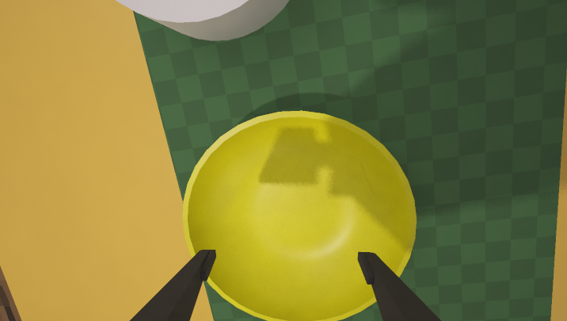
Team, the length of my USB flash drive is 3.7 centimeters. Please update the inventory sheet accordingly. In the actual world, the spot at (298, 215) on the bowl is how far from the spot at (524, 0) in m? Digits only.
0.166
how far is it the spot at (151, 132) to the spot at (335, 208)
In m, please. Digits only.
0.127
